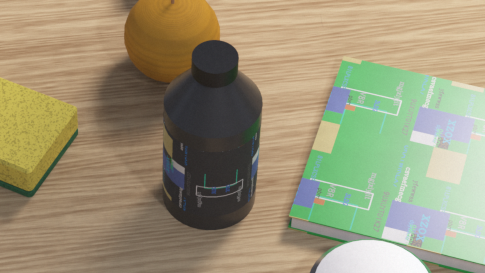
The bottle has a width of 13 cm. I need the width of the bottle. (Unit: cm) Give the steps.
Real span = 13.0 cm, as given
Answer: 13.0 cm
